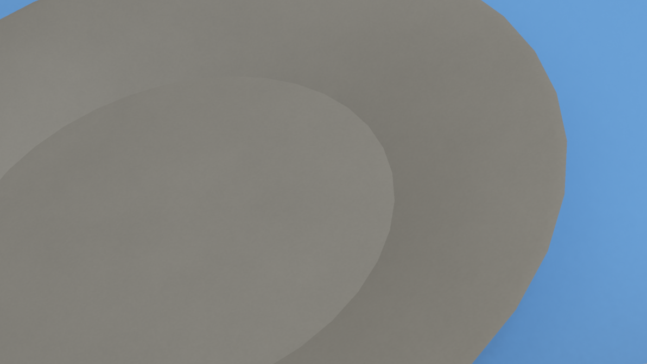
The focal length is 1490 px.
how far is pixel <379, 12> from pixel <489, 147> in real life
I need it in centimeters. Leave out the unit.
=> 6.7
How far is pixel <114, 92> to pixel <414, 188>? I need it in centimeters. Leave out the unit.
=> 10.4
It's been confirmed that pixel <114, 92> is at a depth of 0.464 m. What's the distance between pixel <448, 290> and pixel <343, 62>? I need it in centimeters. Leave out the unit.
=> 10.6
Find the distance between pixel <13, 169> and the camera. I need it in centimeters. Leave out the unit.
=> 44.9
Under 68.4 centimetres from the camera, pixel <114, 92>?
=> yes
